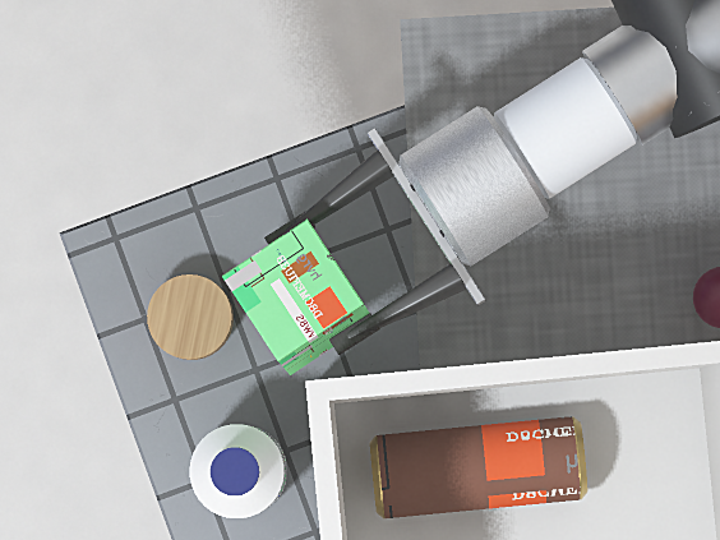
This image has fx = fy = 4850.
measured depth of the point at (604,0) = 3.71 m
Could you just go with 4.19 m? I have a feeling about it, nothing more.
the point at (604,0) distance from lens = 3.71 m
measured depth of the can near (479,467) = 3.04 m
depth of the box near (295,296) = 2.95 m
